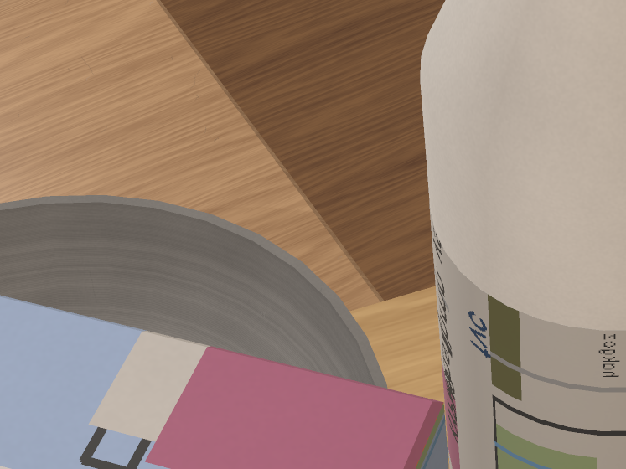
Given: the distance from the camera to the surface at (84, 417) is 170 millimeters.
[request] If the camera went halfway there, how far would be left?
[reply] That would be 85 millimeters.
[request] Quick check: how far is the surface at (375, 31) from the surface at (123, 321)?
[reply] 1430 millimeters
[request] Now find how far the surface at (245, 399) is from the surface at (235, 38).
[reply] I get 1808 millimeters.
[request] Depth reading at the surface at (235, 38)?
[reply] The depth is 1962 millimeters.
